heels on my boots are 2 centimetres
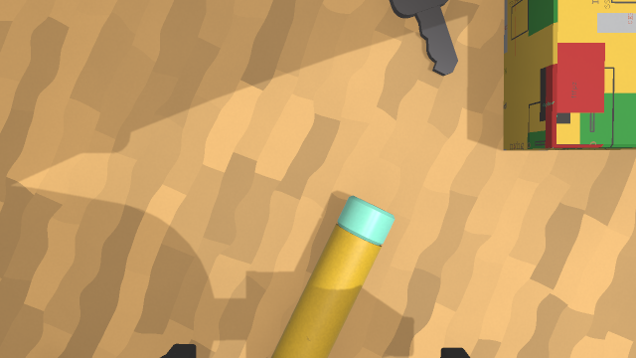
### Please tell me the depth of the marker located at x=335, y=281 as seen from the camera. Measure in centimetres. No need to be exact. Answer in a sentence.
In camera coordinates, the marker located at x=335, y=281 has a depth of 13 centimetres.

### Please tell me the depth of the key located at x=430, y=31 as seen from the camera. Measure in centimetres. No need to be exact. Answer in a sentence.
The z-distance from the camera to the key located at x=430, y=31 is 14 centimetres.

